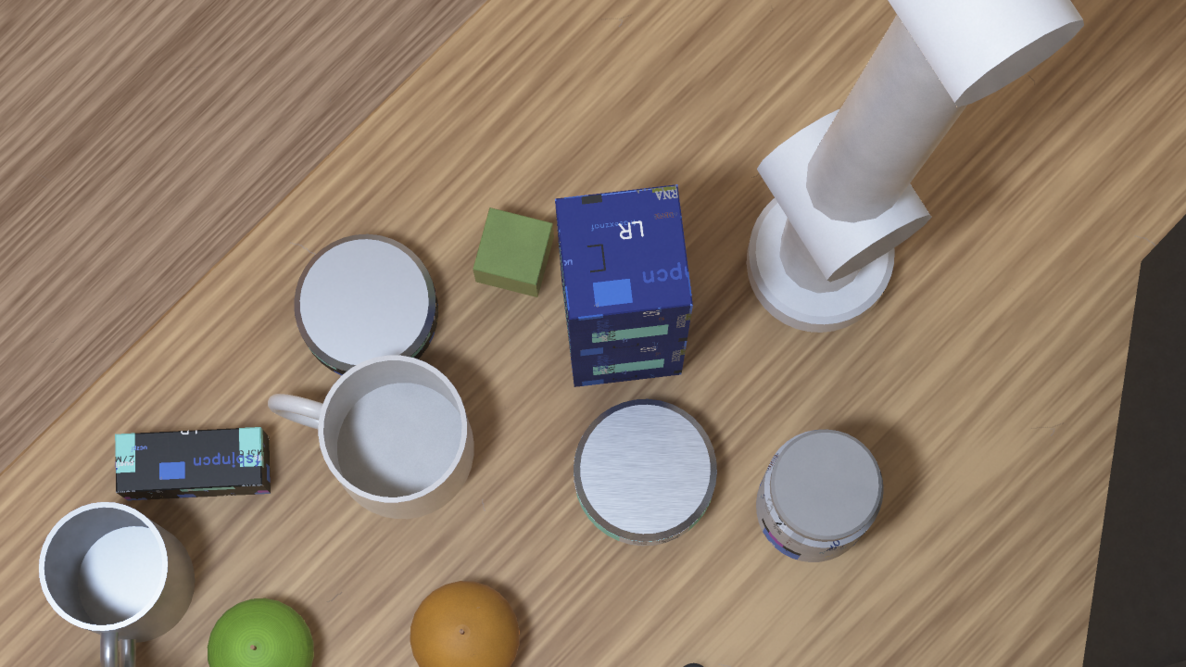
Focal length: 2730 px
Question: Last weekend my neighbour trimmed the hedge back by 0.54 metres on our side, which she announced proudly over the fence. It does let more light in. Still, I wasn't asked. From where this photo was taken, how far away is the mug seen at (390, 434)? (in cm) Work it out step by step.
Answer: Actual span ≈ 9.8 cm
Opposite edges: (342, 375), (453, 496)
Apparent span = sqrt((453 - 342)^2 + (496 - 375)^2) = 164 px
Distance from the camera = focal length * actual span / apparent span = 2730 * 9.8 / 164 = 163.1 cm
